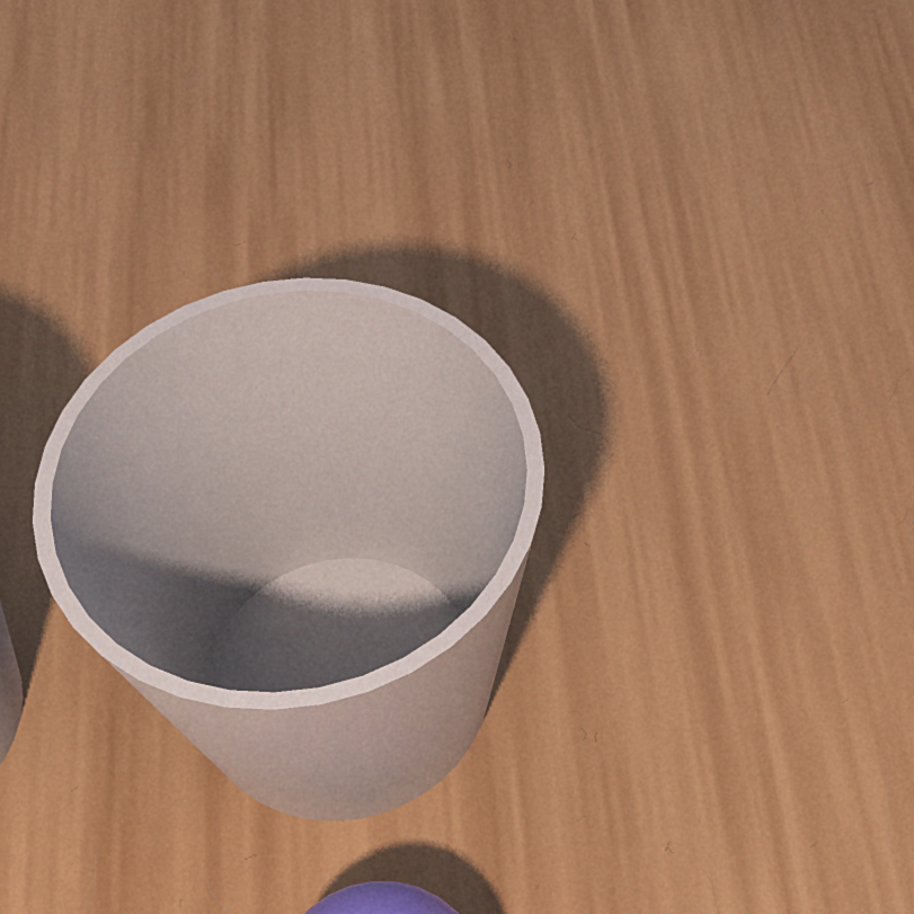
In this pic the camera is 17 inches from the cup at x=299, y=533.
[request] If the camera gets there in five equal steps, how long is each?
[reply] 3.4 inches
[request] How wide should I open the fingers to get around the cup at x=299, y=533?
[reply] 4.2 inches
